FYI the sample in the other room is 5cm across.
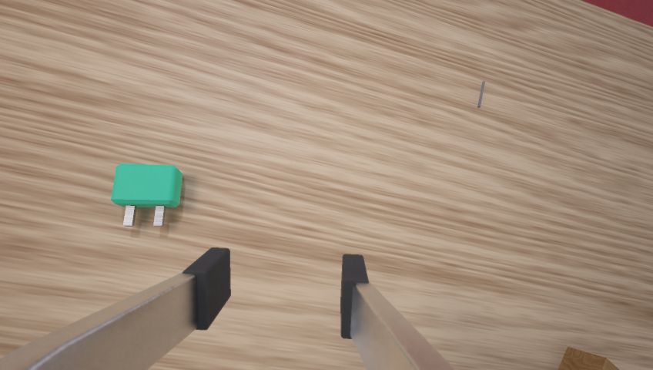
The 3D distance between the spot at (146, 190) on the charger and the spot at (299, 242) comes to 13cm.
